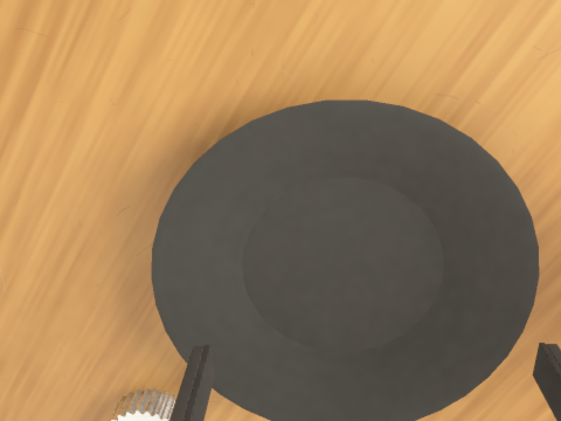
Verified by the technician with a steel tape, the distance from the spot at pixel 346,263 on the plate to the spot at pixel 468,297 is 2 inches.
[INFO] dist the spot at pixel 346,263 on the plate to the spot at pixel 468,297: 2 inches.
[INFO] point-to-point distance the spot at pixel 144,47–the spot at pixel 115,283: 4 inches.
